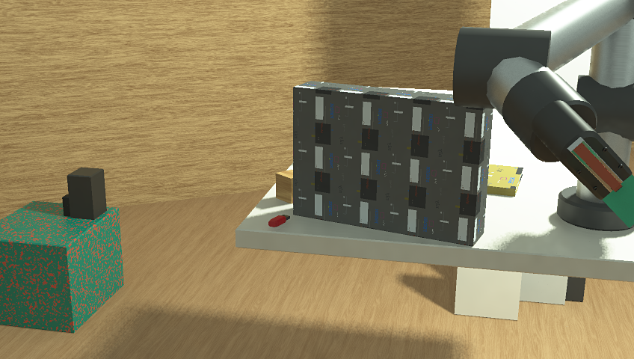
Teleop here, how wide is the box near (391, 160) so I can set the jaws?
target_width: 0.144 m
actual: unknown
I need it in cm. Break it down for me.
Distance from the camera ~ 113.1 cm
Endpoints: (293, 154), (488, 172)
Apparent size = sqrt((488 - 293)**2 + (172 - 154)**2) = 196 px
Focal length ~ 790 px
Real size = distance from the camera * apparent size / focal length = 113.1 * 196 / 790 = 28.1 cm
